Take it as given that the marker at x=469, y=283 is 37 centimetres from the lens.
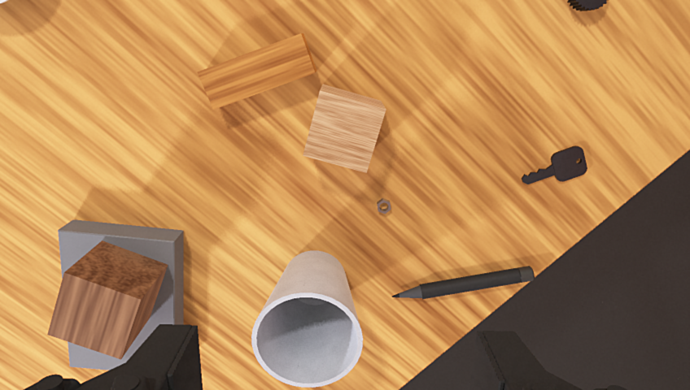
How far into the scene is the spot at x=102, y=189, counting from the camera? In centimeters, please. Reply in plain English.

It's 35.7 centimetres away.

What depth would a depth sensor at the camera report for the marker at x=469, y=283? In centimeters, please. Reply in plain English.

It's 37 centimetres away.

